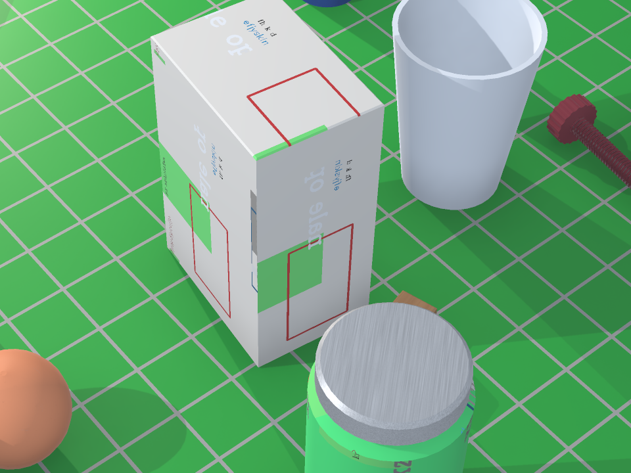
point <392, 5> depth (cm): 93.9
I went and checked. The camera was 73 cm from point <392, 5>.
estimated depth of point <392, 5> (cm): 73
